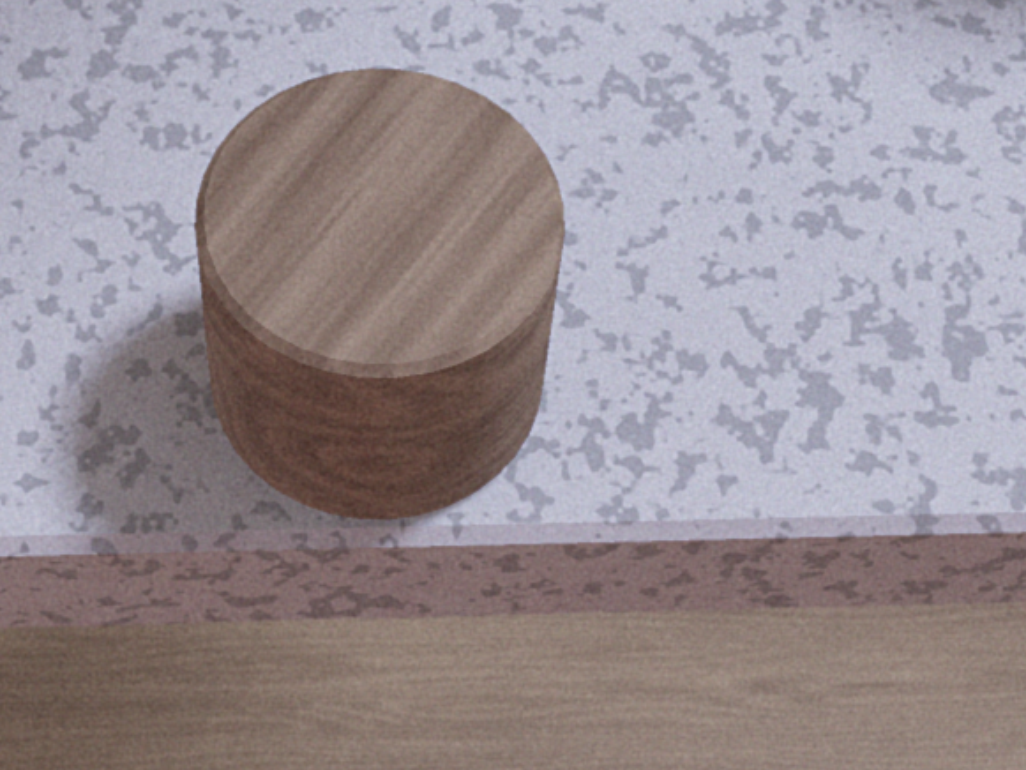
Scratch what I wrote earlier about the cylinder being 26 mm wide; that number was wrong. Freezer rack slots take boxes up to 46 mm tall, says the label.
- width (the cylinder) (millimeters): 43
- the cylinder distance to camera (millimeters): 286
